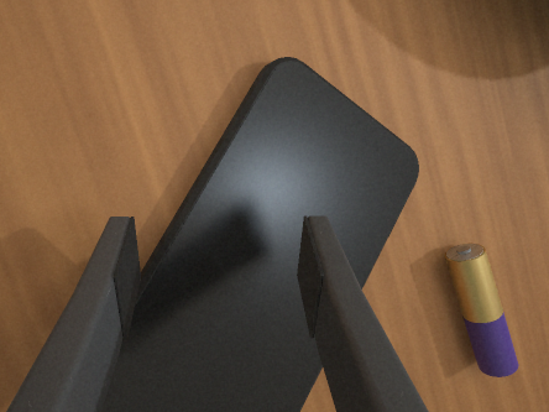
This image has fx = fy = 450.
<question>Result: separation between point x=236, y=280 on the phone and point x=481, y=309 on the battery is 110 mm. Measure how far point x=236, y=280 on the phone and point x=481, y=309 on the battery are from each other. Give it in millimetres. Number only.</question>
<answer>110</answer>
